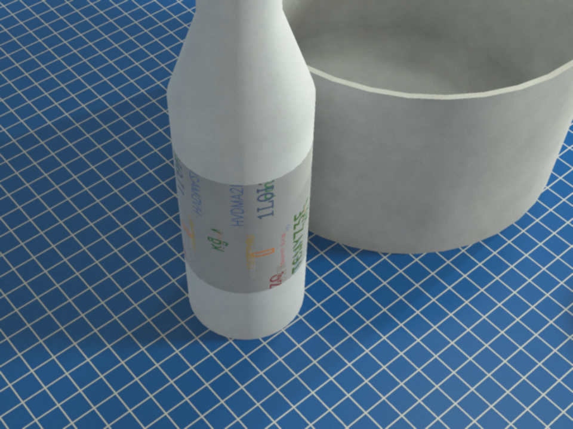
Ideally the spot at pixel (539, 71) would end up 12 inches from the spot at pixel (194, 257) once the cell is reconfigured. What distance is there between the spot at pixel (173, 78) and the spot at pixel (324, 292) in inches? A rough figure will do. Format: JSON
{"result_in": 6}
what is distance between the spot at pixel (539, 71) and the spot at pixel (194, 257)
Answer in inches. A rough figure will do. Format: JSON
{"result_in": 10}
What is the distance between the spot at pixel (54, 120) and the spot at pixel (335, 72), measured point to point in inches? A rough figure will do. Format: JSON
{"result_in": 7}
